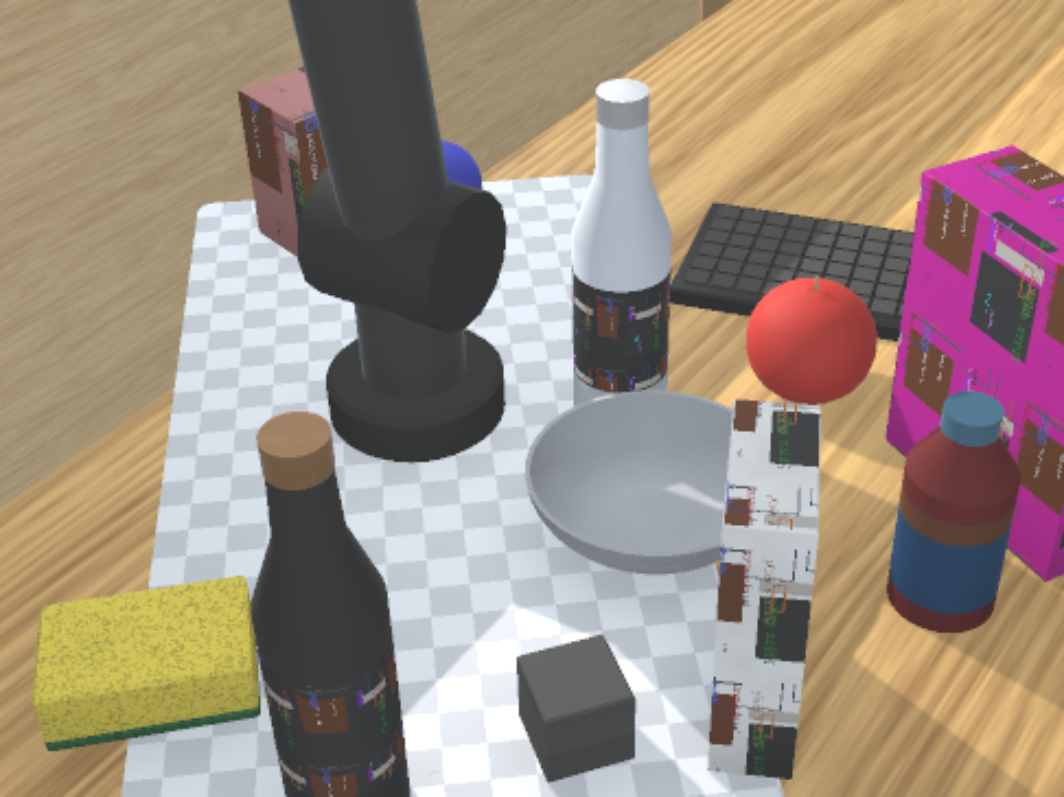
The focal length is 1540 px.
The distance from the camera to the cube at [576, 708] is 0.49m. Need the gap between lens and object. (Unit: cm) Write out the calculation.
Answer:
Depth ≈ 49.0 cm, as given
Answer: 49.0 cm
